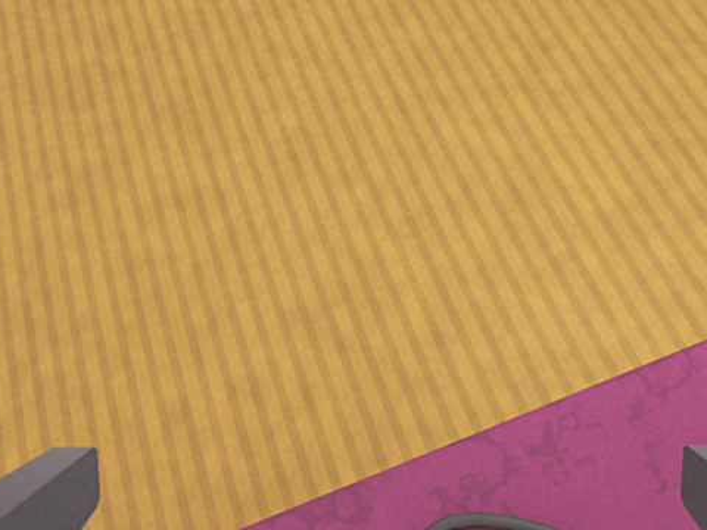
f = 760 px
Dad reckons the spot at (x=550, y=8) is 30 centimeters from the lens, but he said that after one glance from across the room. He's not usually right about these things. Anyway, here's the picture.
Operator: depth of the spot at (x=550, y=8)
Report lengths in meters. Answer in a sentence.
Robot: The camera is separated from the spot at (x=550, y=8) by 1.67 metres.
